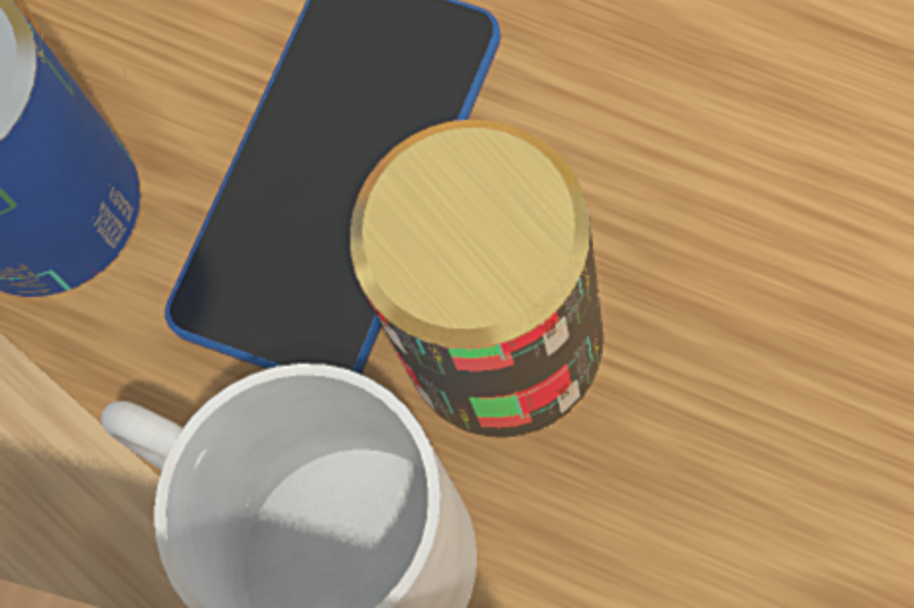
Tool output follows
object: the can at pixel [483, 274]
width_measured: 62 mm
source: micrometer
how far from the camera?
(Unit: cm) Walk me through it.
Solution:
Actual size = 6.2 cm (as stated)
Opposite edges: (385, 328), (590, 226)
Size in pixels = sqrt((590 - 385)^2 + (328 - 226)^2) = 229 px
Focal length: about 1860 px
Distance from the camera = focal length * actual size / size in pixels = 1860 * 6.2 / 229 = 50.4 cm
